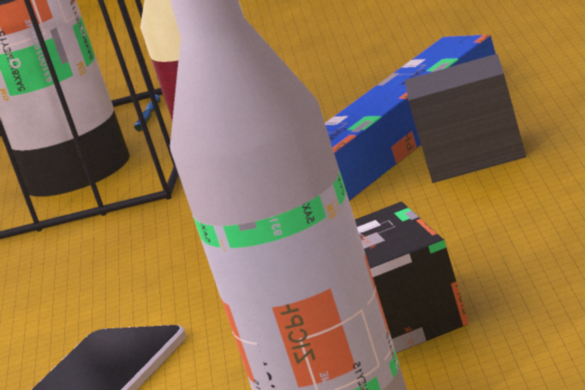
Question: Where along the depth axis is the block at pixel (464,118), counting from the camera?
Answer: ~1.37 meters

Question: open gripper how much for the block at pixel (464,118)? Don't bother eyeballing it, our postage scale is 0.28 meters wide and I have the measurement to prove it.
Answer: ~0.07 meters

